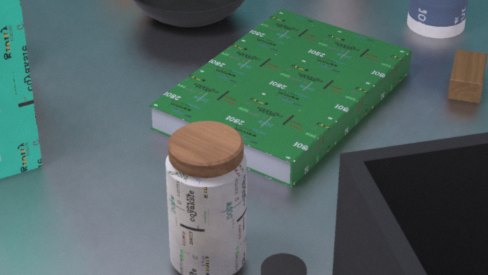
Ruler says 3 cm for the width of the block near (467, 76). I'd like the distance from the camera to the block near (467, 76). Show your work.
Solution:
Actual span = 3.0 cm, as given
Endpoints: (451, 73), (483, 78)
Apparent span = √((483 − 451)² + (78 − 73)²) = 32 px
Focal length ≈ 1000 px
Depth = focal length × actual span ÷ apparent span = 1000 × 3.0 ÷ 32 = 93.8 cm
